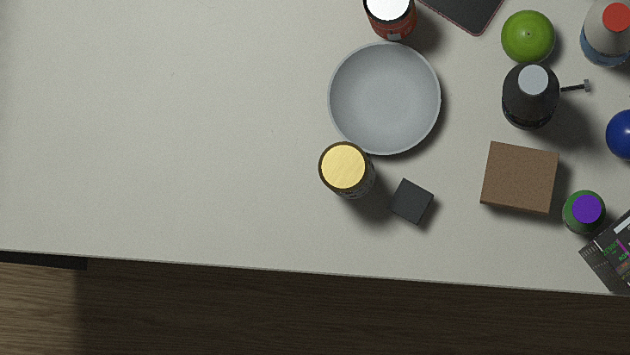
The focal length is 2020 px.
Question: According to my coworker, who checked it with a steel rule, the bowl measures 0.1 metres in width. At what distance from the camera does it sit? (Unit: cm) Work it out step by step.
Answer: True size: about 10.0 cm (given)
Edges: (327, 98), (440, 98)
Apparent size = 440 - 327 = 113 px
Distance from the camera = focal length * true size / apparent size = 2020 * 10.0 / 113 = 178.8 cm
